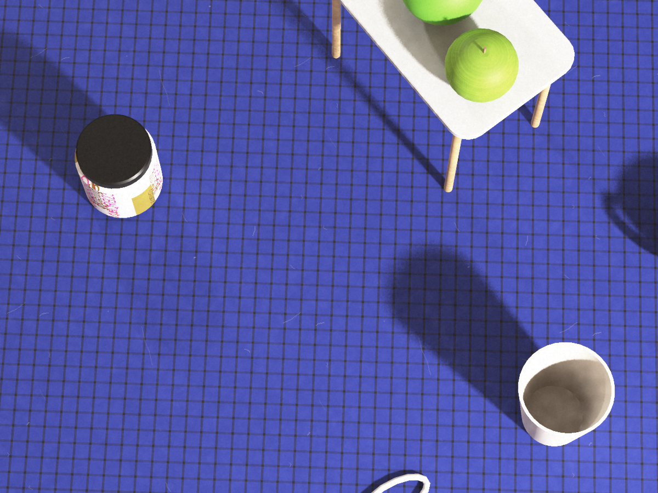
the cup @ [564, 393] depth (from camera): 2 m.
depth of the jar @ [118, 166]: 1.9 m.
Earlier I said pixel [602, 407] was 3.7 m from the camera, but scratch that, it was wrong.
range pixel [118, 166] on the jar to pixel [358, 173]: 0.3 m.
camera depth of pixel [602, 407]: 1.9 m.
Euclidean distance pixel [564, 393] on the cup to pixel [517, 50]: 0.4 m.
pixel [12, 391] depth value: 2 m.
